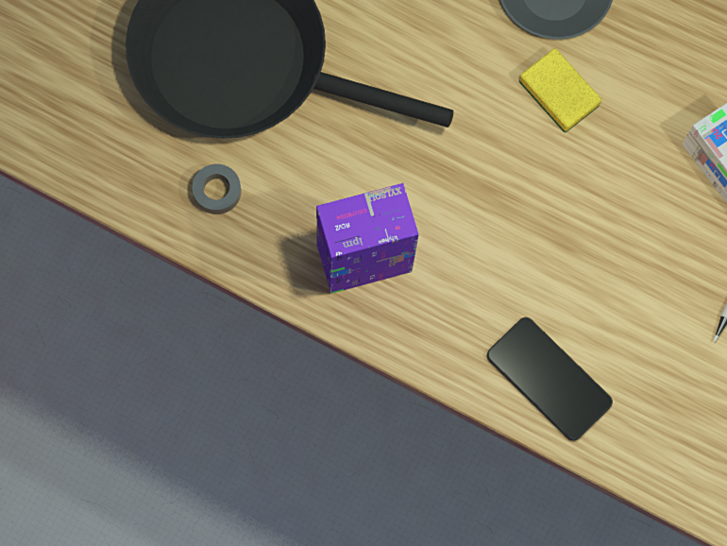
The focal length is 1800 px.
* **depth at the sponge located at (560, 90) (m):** 2.17
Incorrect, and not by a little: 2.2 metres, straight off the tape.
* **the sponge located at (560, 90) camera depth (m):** 2.2
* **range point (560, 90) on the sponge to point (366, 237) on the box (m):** 0.36
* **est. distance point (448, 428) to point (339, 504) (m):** 0.22
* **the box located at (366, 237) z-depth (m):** 2
